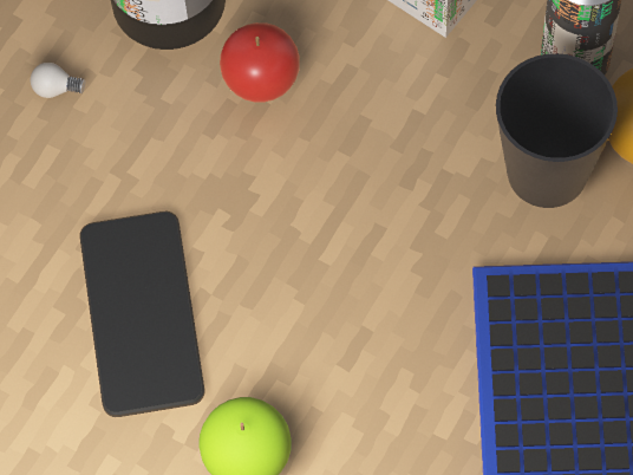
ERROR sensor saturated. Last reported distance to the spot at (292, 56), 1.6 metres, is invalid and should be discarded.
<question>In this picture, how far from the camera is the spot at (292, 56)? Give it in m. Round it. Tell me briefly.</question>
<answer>About 1.8 metres.</answer>
